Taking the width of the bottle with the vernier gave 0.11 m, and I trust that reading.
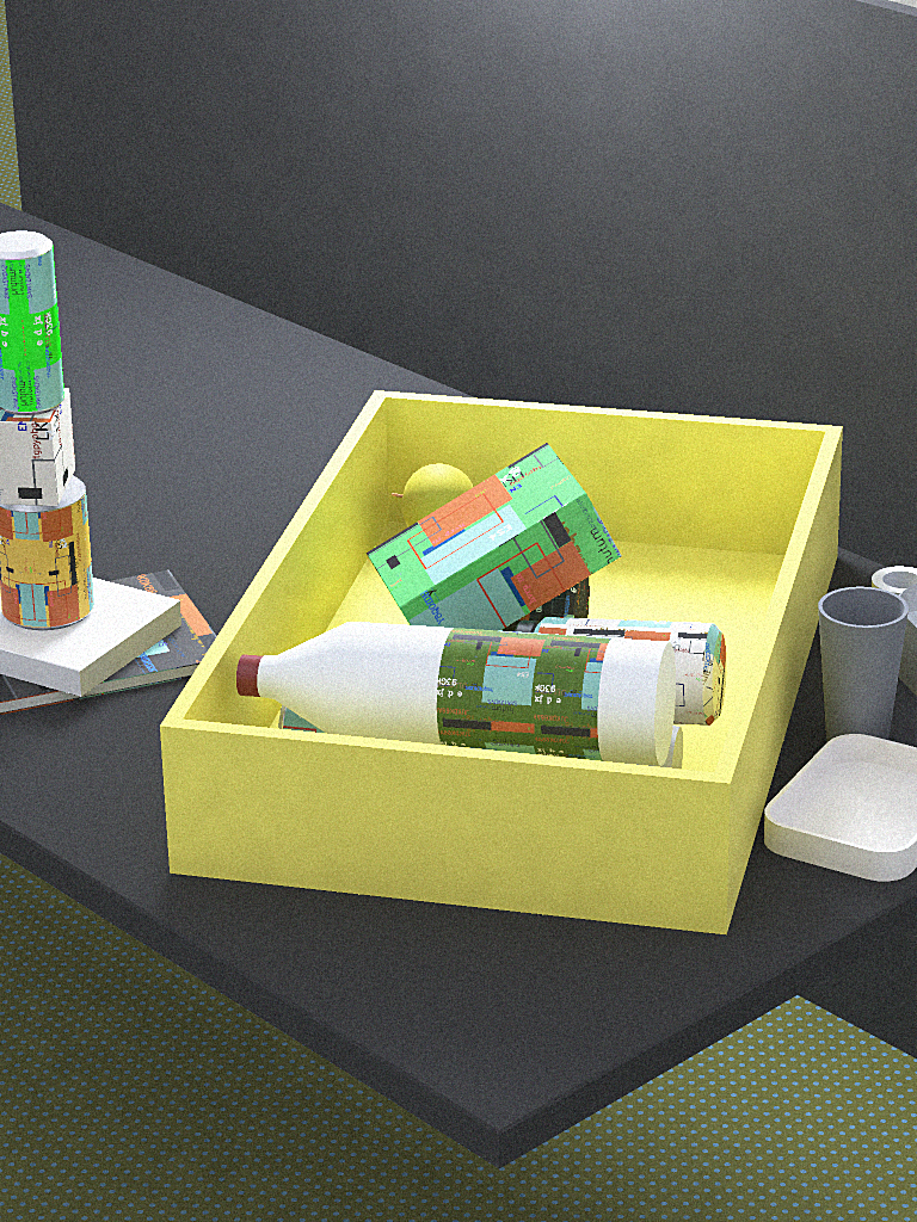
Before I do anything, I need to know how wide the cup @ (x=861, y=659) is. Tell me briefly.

0.08 m

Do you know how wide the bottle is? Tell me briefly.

0.11 m wide.

